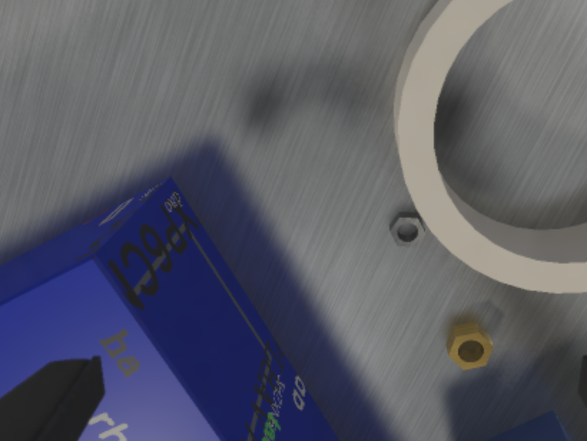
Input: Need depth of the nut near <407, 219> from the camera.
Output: 18.5 centimeters.
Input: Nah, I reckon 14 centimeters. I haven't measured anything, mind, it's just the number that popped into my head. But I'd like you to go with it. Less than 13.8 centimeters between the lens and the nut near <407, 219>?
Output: No.
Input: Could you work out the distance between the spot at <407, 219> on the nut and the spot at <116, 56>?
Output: 9.9 centimeters.
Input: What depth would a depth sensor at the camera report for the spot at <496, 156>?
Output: 17.9 centimeters.
